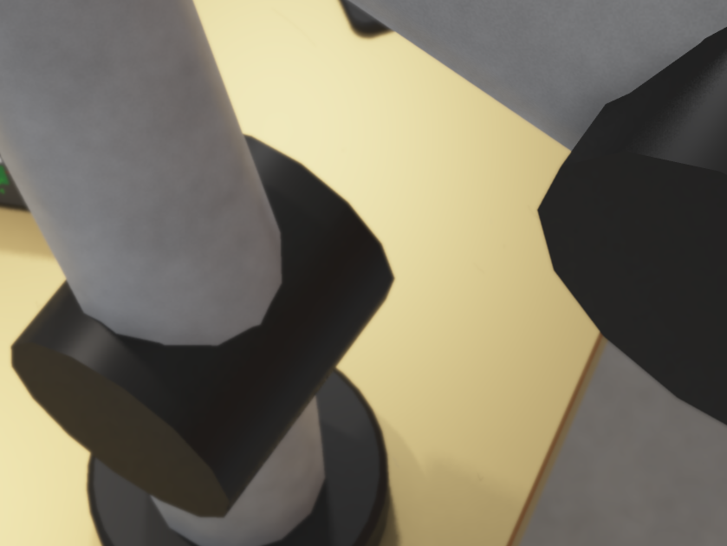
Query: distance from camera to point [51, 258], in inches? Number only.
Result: 41.9
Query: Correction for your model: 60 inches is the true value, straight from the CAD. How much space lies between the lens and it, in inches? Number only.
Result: 60
